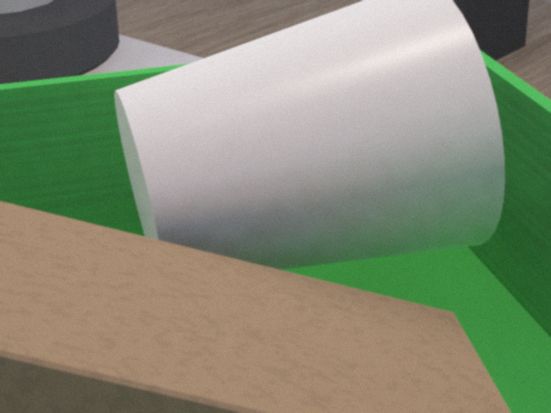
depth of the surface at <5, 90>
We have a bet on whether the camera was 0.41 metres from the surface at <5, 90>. approximately 0.355 metres
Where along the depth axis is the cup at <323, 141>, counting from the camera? approximately 0.29 metres
